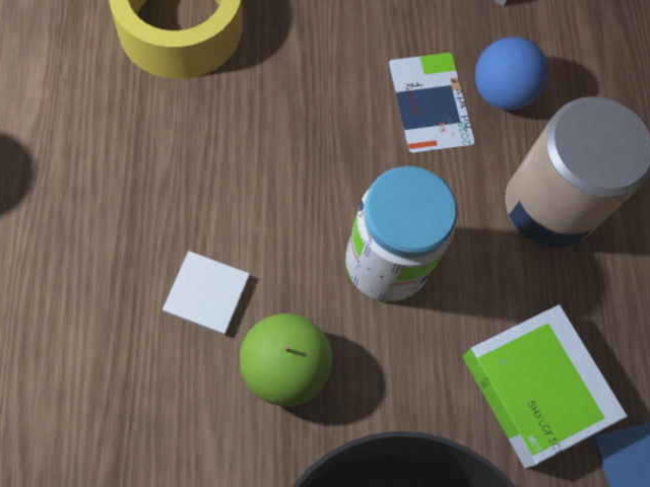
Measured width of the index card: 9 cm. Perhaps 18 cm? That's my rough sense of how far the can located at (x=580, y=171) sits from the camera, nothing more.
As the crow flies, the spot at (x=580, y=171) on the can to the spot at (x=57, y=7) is 44 cm.
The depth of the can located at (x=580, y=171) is 57 cm.
